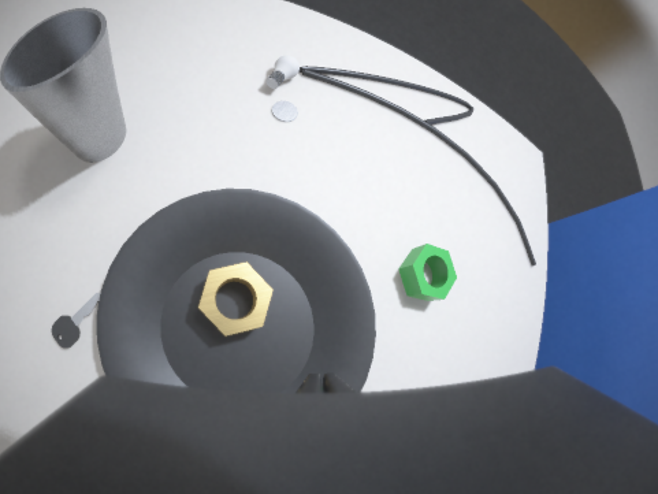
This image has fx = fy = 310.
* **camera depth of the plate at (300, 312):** 20.1 centimeters
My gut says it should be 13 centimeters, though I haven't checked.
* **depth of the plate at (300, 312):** 20.1 centimeters
